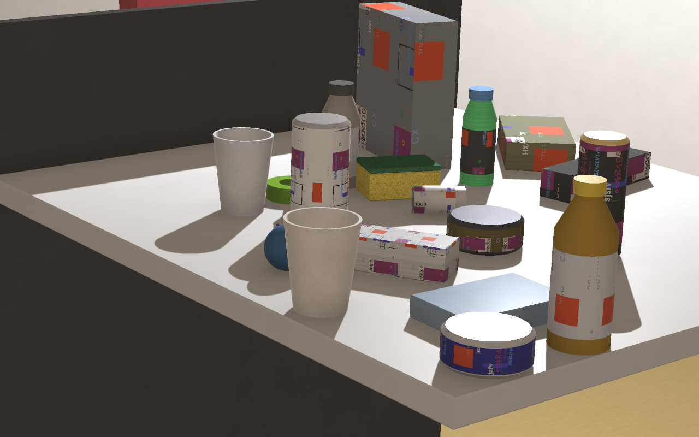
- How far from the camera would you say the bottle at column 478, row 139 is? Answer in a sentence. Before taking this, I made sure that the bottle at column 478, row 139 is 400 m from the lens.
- 400 m can't be right. It looks like about 2.05 m.
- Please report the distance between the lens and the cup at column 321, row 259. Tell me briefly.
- About 1.57 m from the camera.
